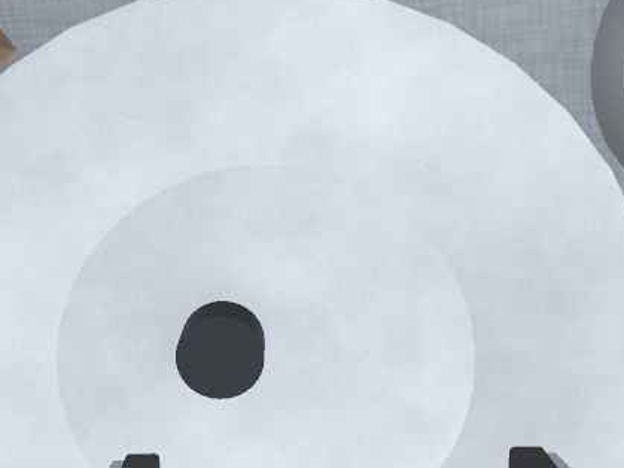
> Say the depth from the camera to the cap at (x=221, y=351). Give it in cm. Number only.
21.2
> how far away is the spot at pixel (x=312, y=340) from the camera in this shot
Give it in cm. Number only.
22.9
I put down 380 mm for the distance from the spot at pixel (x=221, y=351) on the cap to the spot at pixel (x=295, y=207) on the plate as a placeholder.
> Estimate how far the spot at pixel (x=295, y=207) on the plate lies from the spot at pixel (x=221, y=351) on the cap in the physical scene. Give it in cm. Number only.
5.3
